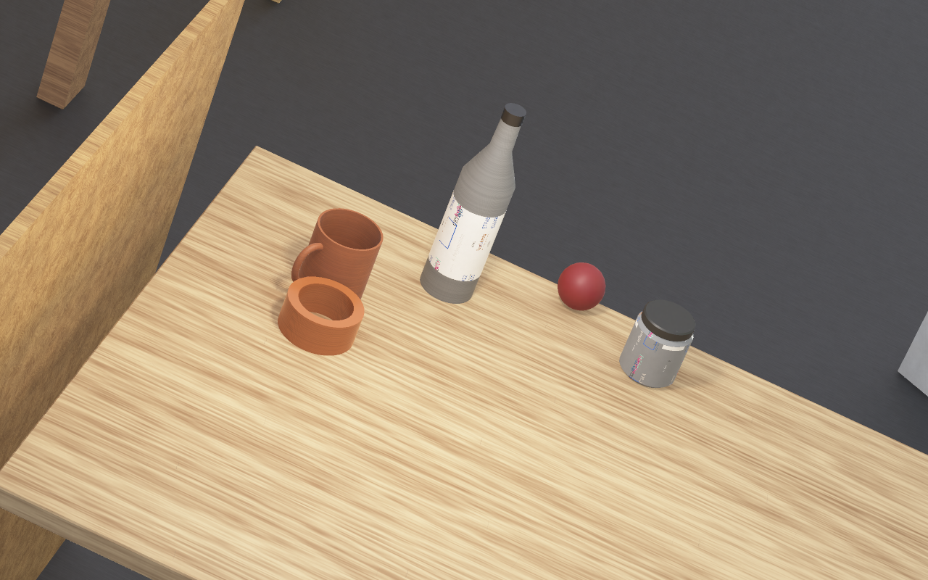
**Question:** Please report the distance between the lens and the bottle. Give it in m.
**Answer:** About 4.29 m from the camera.

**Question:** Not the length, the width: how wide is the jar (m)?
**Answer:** Around 0.08 m across.

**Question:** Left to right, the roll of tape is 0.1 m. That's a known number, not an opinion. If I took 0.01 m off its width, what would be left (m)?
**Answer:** That comes to 0.09 m.

